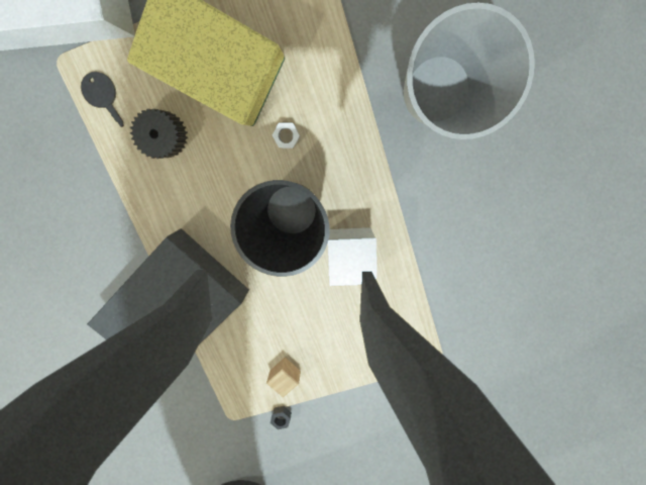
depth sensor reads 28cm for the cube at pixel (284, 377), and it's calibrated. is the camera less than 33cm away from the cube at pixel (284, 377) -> Yes.
